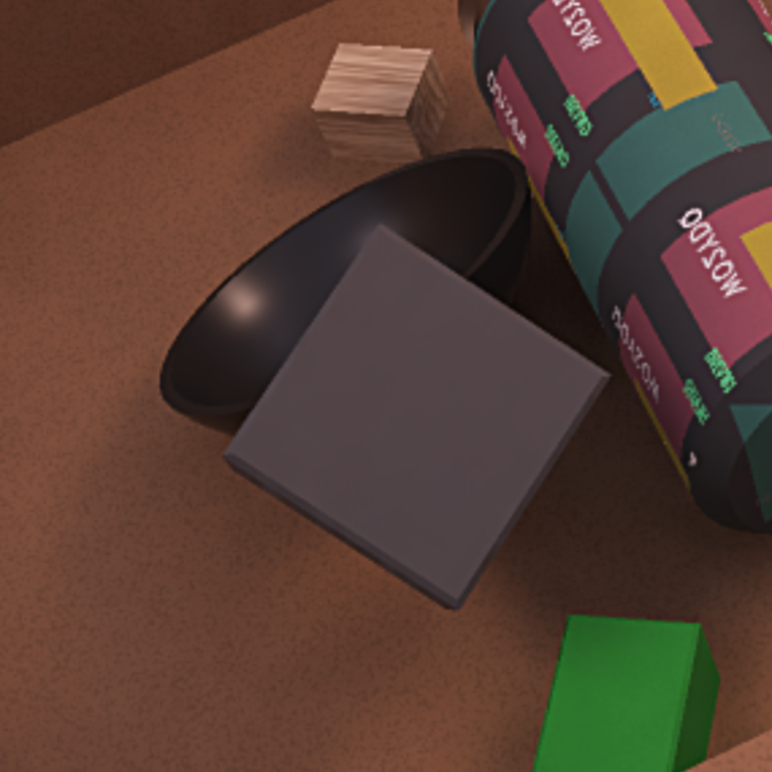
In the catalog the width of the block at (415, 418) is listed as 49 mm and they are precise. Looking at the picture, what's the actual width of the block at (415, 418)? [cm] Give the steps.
Actual span ~ 4.9 cm, as given
Answer: 4.9 cm
